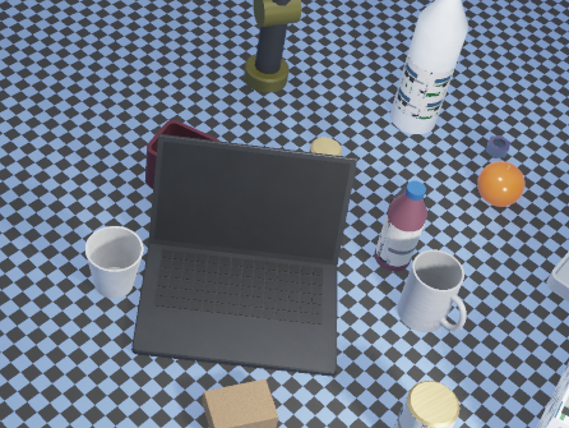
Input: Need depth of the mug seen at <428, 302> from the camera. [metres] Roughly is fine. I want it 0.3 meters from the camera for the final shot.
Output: The depth is 1.6 meters.
